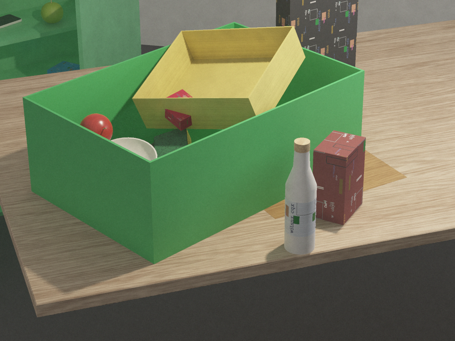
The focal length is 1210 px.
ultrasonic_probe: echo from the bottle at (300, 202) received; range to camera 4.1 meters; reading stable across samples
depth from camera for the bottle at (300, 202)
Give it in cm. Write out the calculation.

Depth = 410.0 cm (from the question)
No estimate is needed, so the answer is 410.0 cm.
